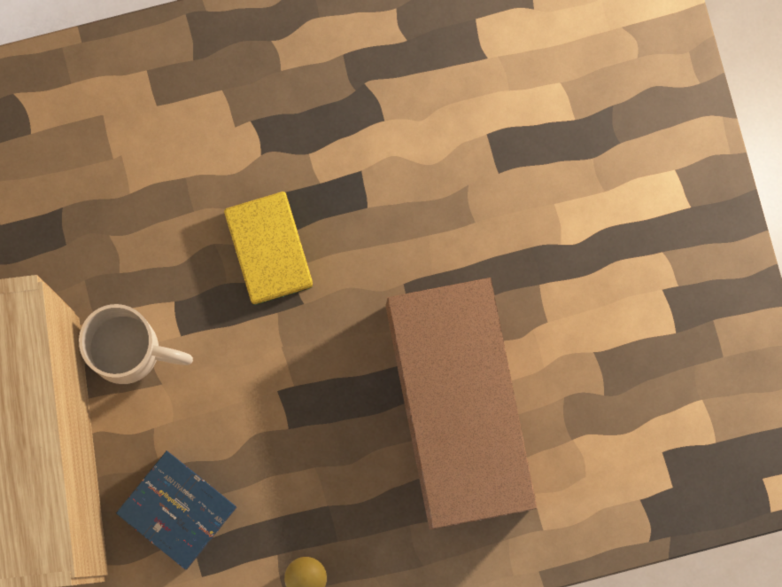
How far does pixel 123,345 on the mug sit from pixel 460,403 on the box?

Looks like 1.1 feet.

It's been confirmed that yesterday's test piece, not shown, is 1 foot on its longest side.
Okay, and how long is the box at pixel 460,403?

0.7 feet or so.

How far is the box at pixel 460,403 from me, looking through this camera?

Roughly 7.2 feet from the viewpoint.

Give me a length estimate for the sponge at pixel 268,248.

That's around 0.3 feet.

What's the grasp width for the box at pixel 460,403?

About 0.3 feet.

